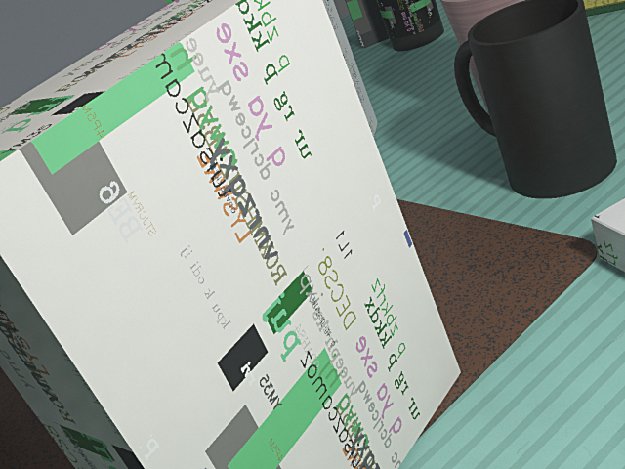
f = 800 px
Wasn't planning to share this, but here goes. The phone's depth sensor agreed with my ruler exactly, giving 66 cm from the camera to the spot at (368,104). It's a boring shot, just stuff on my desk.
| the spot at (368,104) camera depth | 66 cm |
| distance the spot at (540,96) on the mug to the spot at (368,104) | 23 cm |
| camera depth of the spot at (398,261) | 34 cm |
